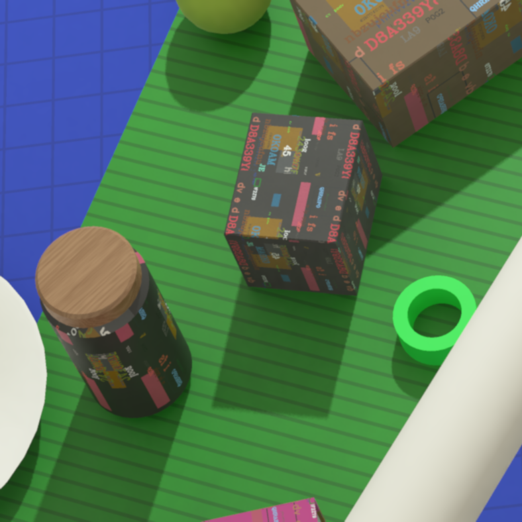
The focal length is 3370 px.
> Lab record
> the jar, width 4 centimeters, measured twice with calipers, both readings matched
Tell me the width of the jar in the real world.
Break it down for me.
True span = 4.0 cm (given)
No estimate is needed, so the answer is 4.0 cm.
